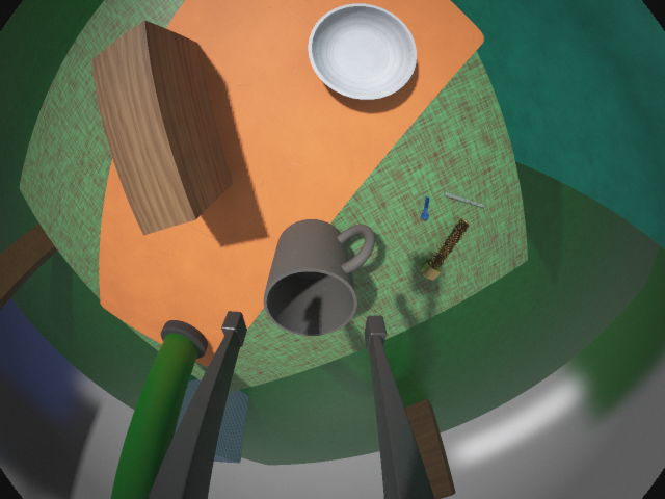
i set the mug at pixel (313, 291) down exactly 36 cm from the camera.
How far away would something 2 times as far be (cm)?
Going by the figure you gave, it's 72 cm.
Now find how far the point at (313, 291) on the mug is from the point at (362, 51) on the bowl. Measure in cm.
The point at (362, 51) on the bowl and the point at (313, 291) on the mug are 32.9 cm apart.
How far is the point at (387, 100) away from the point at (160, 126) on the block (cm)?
From the point at (160, 126) on the block to the point at (387, 100) it is 24.8 cm.
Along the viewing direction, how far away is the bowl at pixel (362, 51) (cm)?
The bowl at pixel (362, 51) is at a depth of 22.1 cm.
